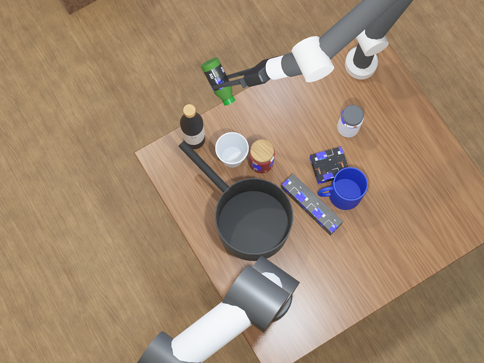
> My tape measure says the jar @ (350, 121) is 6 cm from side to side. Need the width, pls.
6 cm wide.
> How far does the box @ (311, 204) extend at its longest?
It's 19 cm long.
